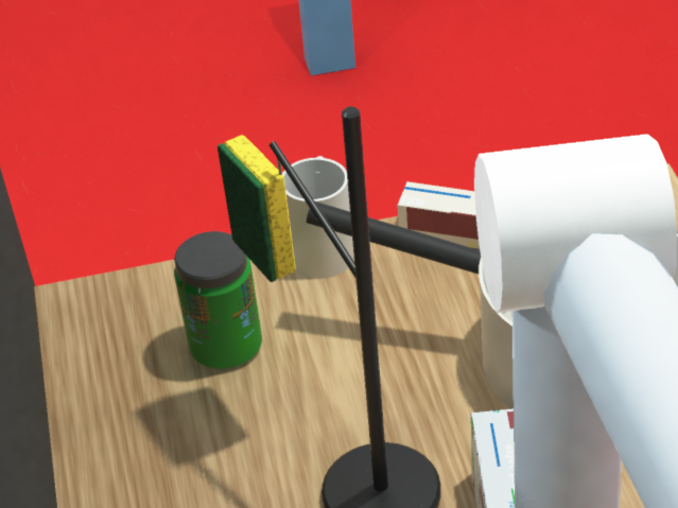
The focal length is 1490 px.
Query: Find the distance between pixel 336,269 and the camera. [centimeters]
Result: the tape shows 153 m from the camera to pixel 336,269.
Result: It looks closer to 153 cm, so I'd double-check that 153 m.
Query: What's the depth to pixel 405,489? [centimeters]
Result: Around 130 cm.
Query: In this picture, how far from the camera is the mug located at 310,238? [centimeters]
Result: Around 149 cm.
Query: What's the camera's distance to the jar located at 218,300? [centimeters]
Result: Around 138 cm.
